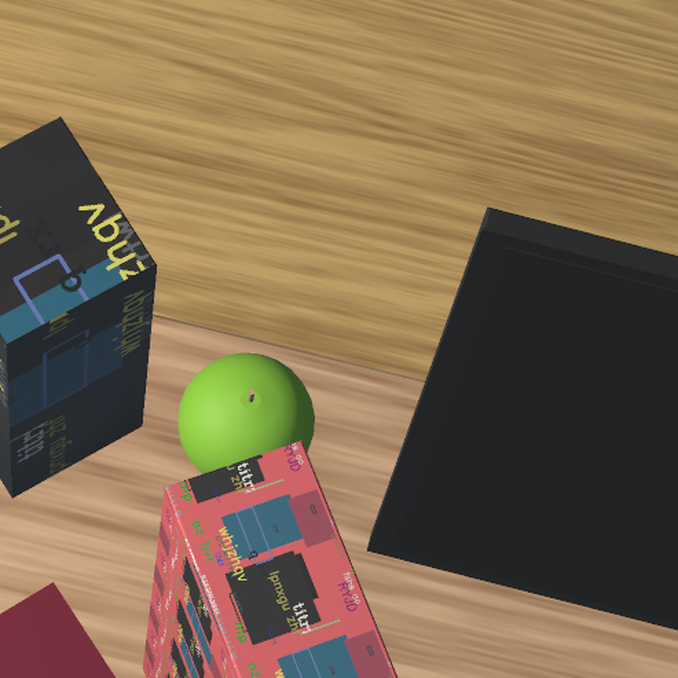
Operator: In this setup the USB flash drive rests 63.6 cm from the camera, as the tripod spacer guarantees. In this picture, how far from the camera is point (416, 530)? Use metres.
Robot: 1.184 m.
